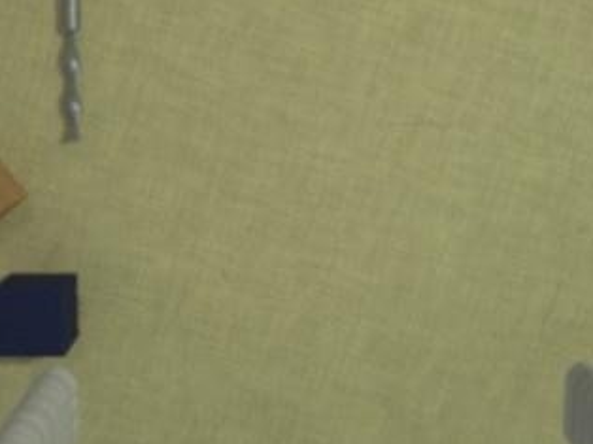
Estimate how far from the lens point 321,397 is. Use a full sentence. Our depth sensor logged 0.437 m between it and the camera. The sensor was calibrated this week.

The camera sees point 321,397 at a depth of 0.437 m.

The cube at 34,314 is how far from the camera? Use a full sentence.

Seen from the camera, the cube at 34,314 lies at a depth of 0.388 m.

